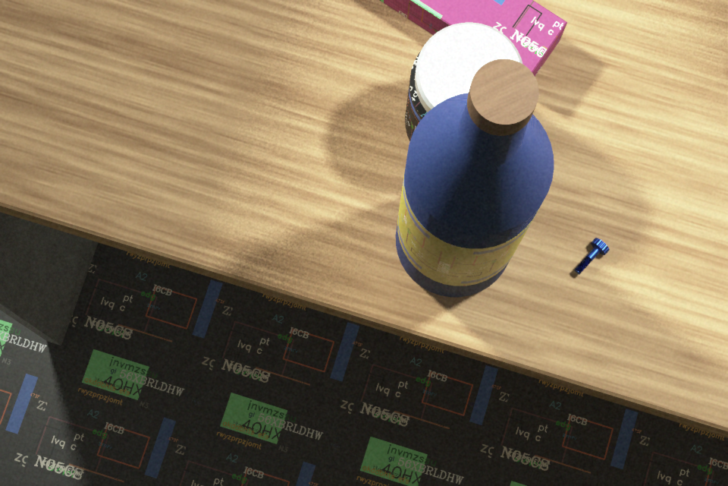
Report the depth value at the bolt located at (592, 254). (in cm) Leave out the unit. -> 89
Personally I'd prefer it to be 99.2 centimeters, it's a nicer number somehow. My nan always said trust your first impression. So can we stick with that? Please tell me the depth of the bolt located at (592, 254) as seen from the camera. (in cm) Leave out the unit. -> 89
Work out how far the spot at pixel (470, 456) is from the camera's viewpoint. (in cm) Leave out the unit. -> 176.7
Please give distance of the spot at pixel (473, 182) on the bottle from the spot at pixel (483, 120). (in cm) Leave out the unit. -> 7.4
